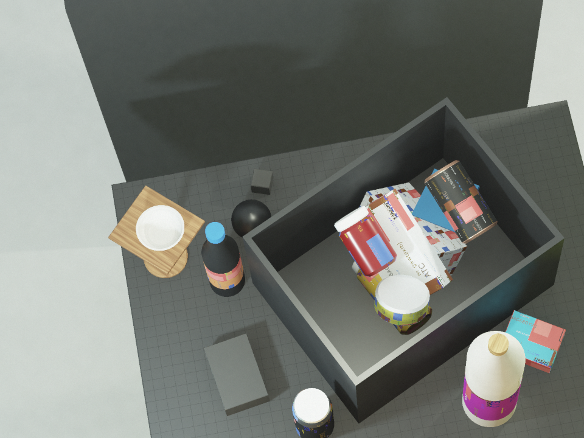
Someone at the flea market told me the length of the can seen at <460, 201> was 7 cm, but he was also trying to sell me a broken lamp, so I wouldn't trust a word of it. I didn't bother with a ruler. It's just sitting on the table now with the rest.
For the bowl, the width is 8 cm.
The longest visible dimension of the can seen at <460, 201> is 12 cm.
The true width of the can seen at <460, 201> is 6 cm.
